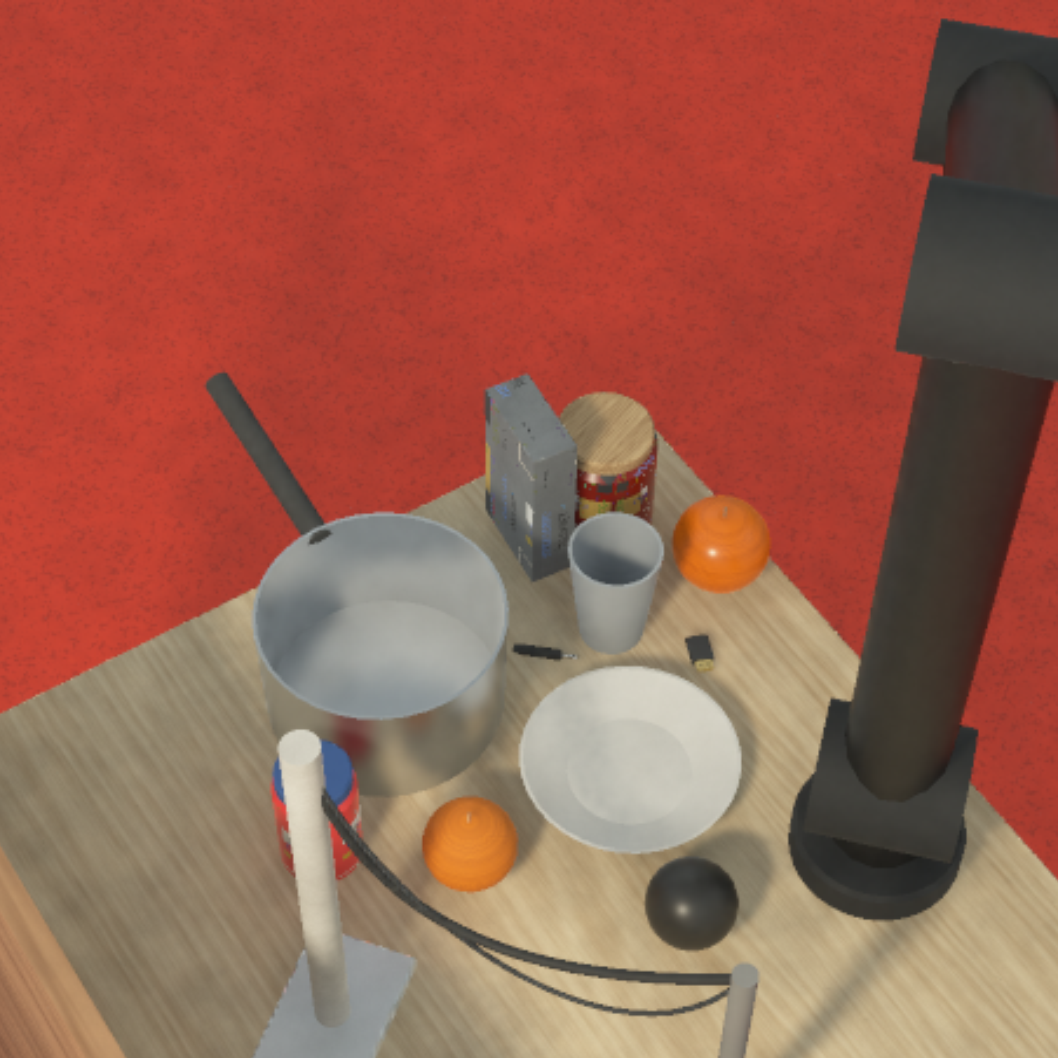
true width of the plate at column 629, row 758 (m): 0.17
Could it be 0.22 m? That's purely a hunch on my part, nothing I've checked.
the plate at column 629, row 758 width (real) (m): 0.17
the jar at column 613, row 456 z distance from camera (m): 1.95
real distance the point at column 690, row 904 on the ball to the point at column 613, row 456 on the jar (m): 0.39
